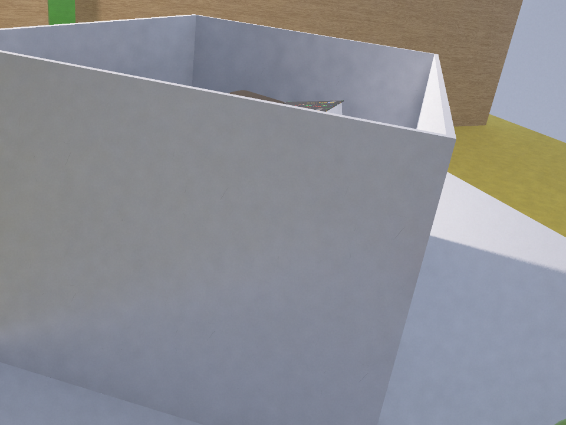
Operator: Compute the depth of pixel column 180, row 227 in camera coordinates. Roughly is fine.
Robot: Pixel column 180, row 227 sits about 0.3 metres away.
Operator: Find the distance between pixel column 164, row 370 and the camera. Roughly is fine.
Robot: Approximately 0.34 metres.
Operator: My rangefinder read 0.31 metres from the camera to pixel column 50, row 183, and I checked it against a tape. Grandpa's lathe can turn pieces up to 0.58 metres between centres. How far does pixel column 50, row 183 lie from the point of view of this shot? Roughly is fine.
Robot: That's given as 0.31 metres.
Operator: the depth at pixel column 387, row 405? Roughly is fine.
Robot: 0.39 metres.
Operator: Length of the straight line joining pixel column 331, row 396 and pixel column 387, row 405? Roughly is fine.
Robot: Straight line: 0.09 metres.
